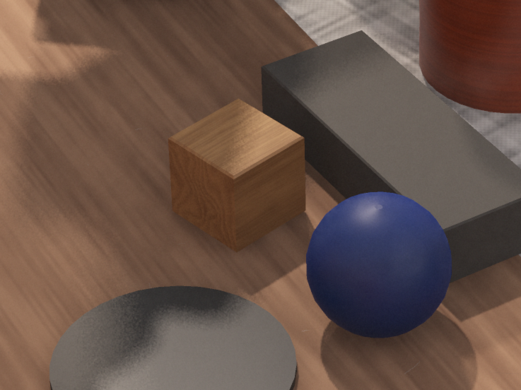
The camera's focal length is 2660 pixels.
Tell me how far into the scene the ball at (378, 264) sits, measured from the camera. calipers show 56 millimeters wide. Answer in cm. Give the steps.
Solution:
Real size: about 5.6 cm (given)
Edges: (306, 265), (451, 265)
Size in pixels = 451 - 306 = 145 px
Distance = focal length * real size / size in pixels = 2660 * 5.6 / 145 = 102.7 cm
